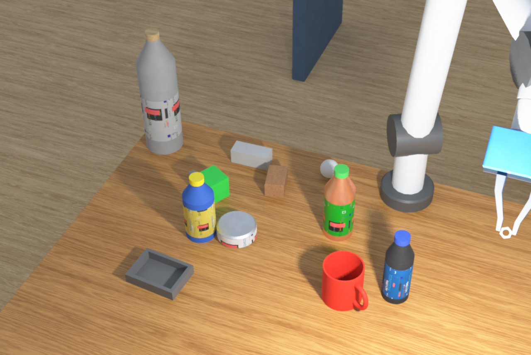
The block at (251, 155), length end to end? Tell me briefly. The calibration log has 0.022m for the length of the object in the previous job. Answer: My estimate is 0.1m.
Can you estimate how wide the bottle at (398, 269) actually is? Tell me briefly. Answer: roughly 0.05m
